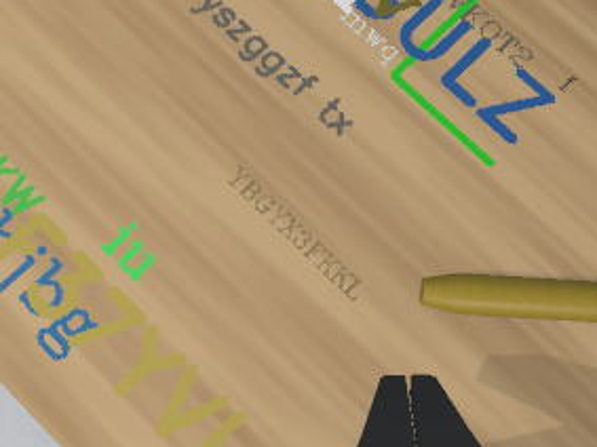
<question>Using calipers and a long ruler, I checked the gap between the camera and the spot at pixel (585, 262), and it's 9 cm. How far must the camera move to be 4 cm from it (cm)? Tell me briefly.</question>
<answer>It works out to 5 cm.</answer>
